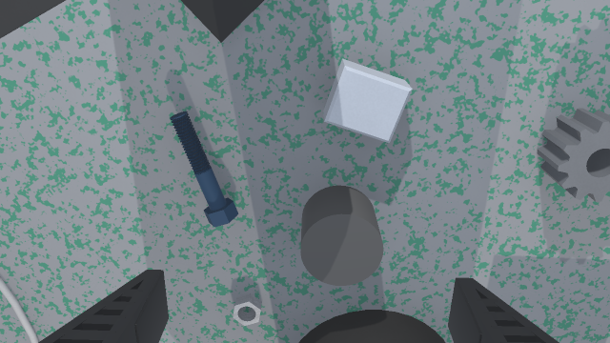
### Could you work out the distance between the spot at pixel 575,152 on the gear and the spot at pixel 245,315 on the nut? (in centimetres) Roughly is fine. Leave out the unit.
17

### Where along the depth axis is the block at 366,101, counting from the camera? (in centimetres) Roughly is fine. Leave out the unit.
19

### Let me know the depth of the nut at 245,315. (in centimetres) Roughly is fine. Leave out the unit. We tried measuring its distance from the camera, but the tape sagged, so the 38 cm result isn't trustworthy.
25

